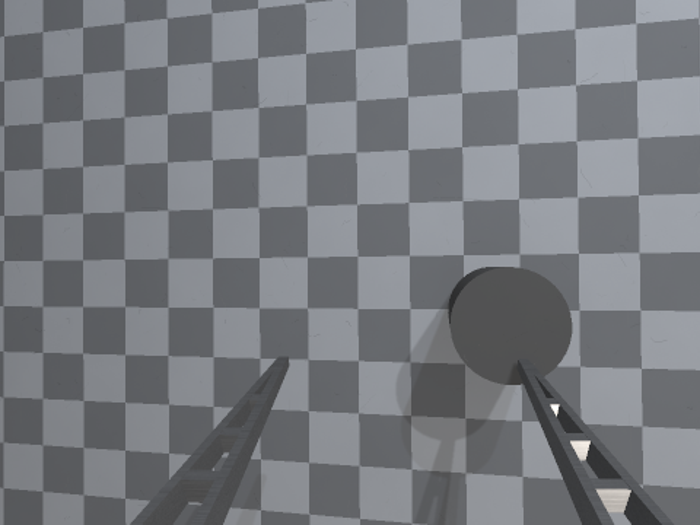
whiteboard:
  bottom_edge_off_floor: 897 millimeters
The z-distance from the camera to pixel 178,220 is 241 millimeters.
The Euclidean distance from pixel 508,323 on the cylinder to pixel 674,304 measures 104 millimeters.
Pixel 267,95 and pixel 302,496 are 237 millimeters apart.
